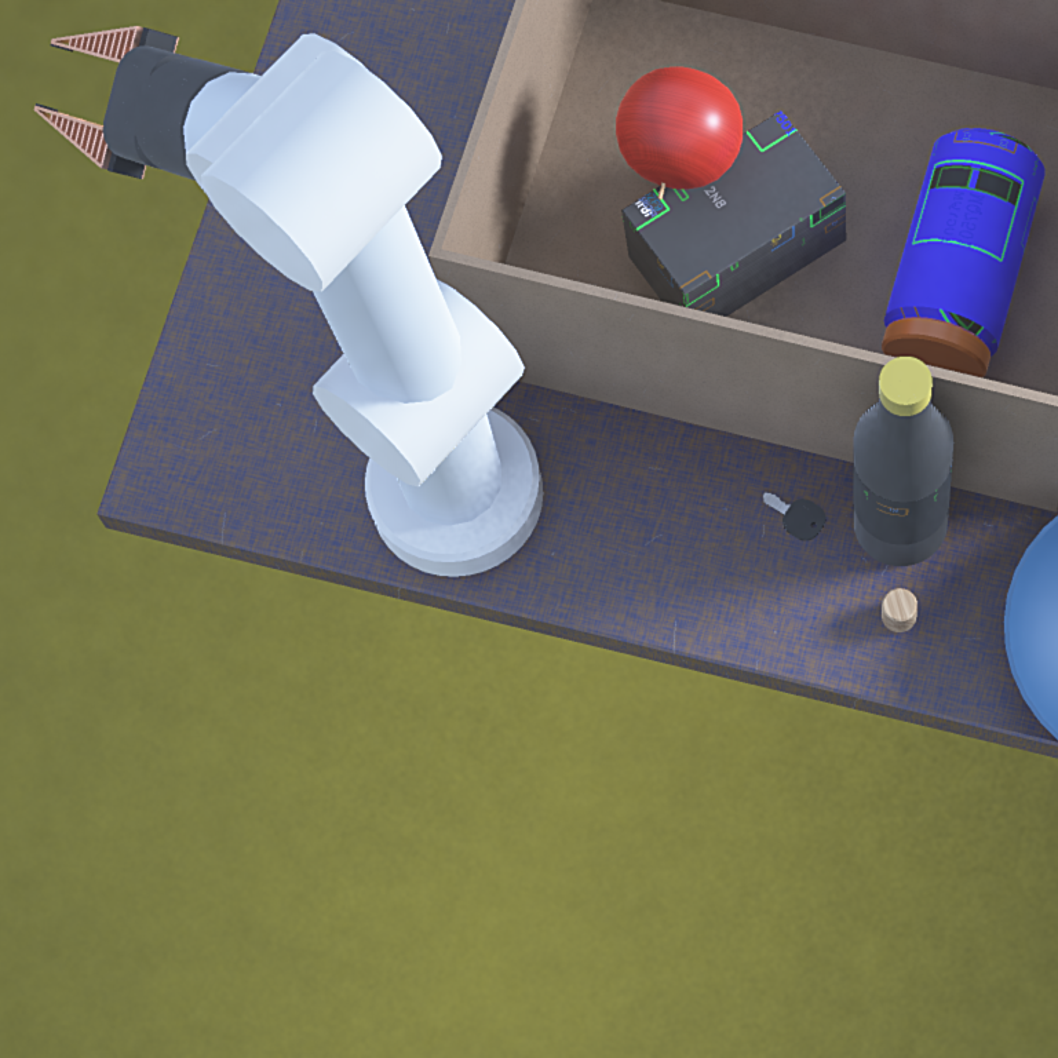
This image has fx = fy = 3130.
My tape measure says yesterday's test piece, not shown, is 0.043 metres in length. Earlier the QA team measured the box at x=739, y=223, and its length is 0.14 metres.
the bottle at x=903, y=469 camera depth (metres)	1.89
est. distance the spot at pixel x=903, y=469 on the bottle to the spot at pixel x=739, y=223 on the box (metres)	0.24
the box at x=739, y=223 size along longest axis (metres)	0.14
